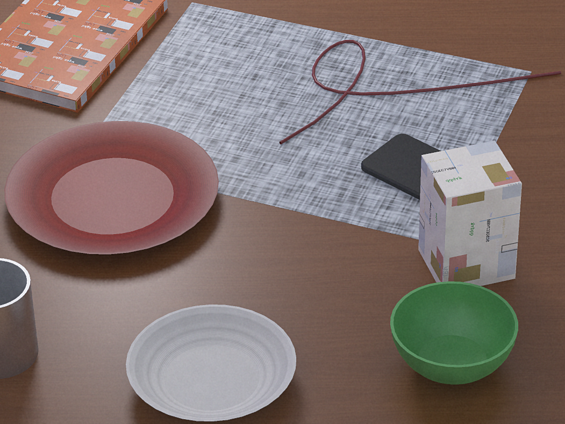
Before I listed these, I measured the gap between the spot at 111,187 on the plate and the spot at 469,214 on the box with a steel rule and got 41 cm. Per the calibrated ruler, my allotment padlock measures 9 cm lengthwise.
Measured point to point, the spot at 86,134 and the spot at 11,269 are 31 cm apart.
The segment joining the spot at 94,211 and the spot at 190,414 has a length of 33 cm.
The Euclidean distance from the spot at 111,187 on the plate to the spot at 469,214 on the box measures 41 cm.
